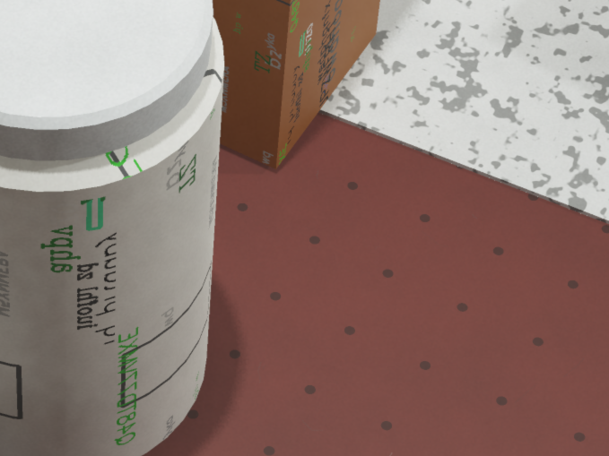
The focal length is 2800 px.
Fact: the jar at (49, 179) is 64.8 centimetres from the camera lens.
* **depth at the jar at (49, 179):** 64.8 centimetres
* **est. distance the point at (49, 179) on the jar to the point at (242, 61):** 15.3 centimetres
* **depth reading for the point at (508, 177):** 82.3 centimetres
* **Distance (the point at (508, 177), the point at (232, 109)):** 8.4 centimetres
